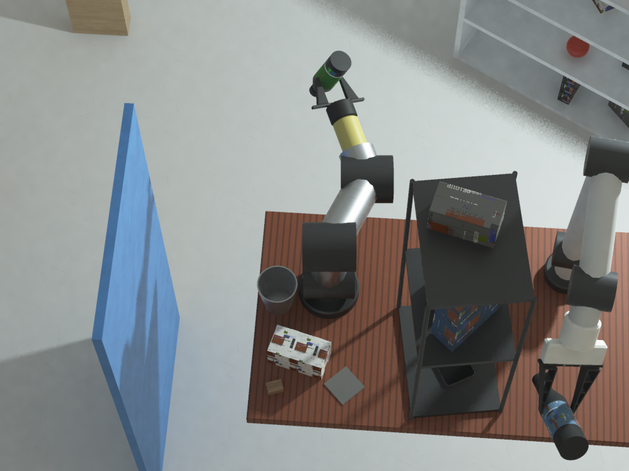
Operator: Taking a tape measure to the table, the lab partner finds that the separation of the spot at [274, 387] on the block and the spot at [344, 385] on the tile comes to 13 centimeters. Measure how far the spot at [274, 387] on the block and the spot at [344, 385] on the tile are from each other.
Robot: 13 centimeters
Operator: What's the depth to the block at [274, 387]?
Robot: approximately 295 centimeters
